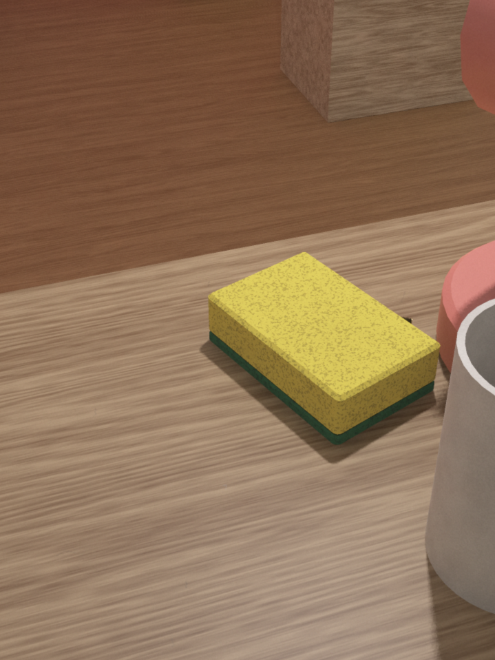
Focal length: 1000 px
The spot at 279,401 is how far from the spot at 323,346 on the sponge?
approximately 38 mm
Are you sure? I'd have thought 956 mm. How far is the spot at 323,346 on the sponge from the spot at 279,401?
approximately 38 mm
